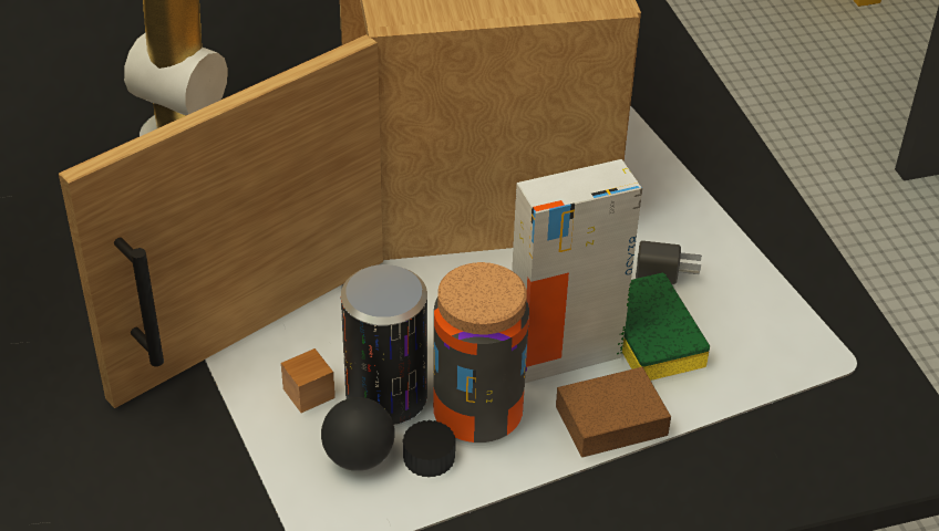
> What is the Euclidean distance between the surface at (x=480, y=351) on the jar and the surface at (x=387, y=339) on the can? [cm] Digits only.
7.2
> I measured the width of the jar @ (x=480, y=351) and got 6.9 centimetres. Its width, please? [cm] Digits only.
6.9
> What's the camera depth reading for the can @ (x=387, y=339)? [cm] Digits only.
114.6
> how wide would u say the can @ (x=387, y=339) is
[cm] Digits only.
6.3
